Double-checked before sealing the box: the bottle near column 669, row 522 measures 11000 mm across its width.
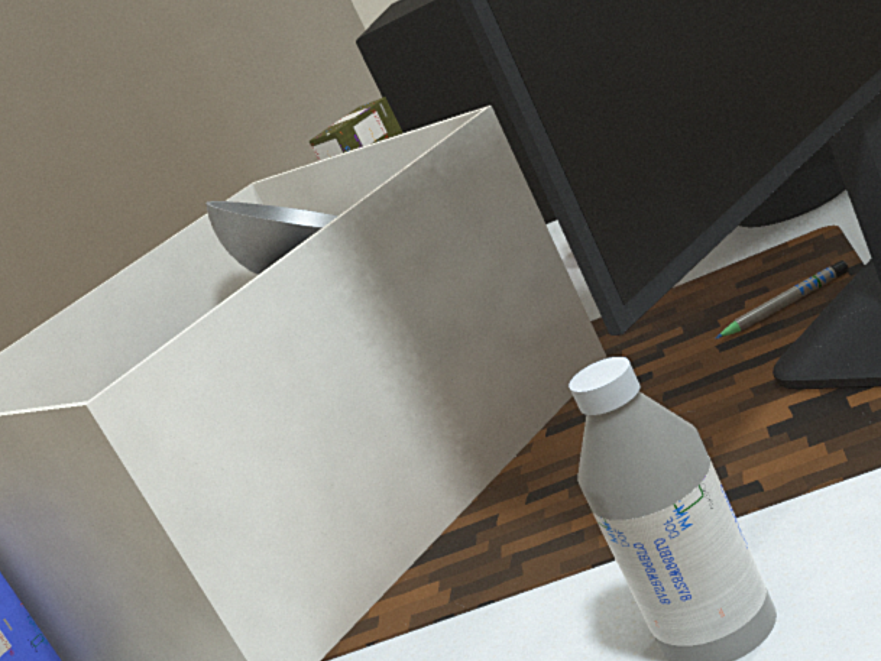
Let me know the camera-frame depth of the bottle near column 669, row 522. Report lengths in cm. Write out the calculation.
11000 mm can't be right, so I'll go by the picture.
True size ~ 5.9 cm
Edge pixels: (606, 539), (720, 485)
Size in pixels = sqrt((720 - 606)**2 + (539 - 485)**2) = 126 px
Focal length ~ 1280 px
Depth = focal length * true size / size in pixels = 1280 * 5.9 / 126 = 59.9 cm
